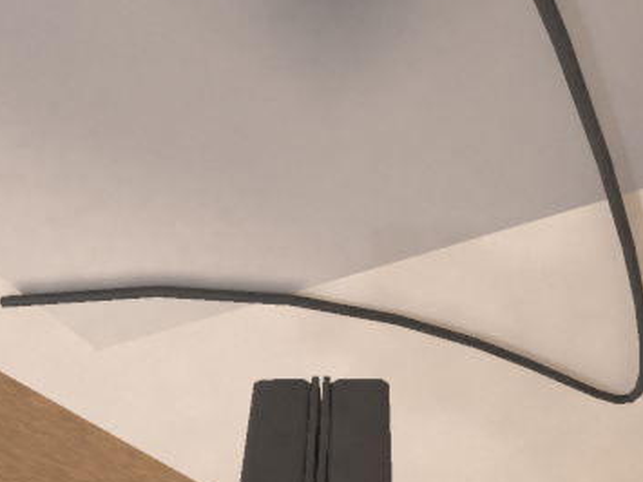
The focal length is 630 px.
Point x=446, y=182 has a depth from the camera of 19 cm.
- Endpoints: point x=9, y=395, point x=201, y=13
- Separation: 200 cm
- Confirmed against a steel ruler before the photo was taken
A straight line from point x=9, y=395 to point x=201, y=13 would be 200 cm long.
